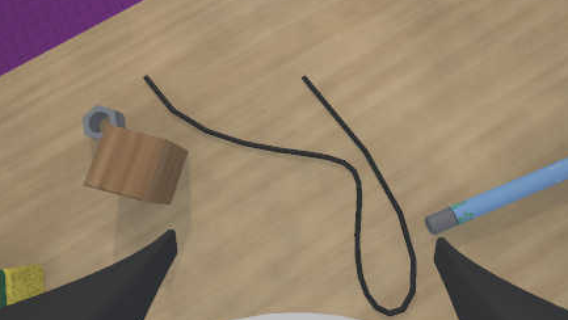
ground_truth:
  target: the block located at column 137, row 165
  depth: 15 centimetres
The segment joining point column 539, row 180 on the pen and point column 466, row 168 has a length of 3.1 centimetres.
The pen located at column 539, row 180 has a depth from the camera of 14.7 centimetres.
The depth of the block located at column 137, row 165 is 15 centimetres.
